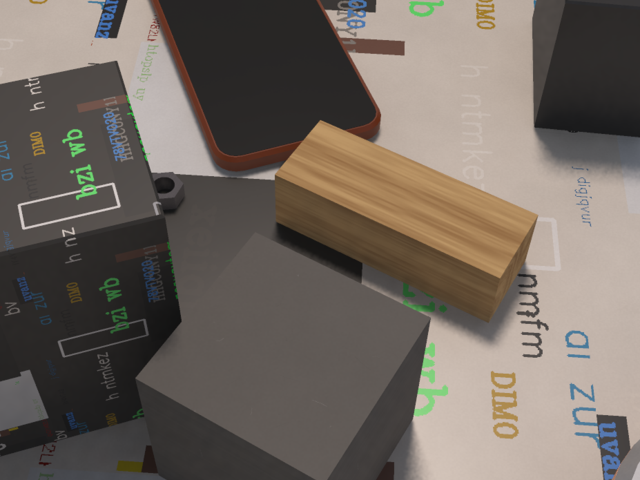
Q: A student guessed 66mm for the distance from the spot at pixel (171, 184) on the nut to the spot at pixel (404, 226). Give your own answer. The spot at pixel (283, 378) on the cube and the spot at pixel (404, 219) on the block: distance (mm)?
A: ~96mm
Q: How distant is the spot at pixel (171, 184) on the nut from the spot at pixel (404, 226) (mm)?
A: About 95mm, straight-line.
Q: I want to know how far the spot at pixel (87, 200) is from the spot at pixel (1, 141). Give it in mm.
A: It's about 33mm.
